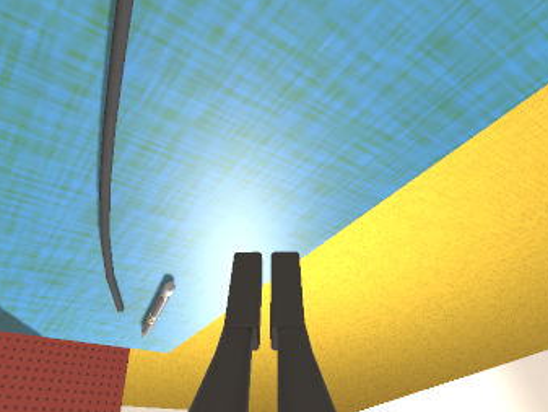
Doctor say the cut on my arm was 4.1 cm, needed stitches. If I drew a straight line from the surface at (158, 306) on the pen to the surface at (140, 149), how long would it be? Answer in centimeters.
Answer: 19.9
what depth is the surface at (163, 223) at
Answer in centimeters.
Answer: 29.1
